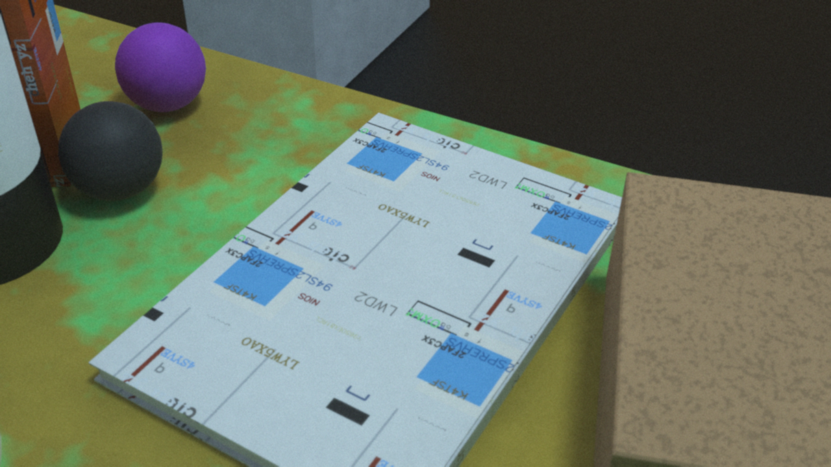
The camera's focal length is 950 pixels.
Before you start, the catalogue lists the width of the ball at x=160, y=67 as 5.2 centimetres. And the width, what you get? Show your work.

True span = 5.2 cm (from the question)
Answer: 5.2 cm
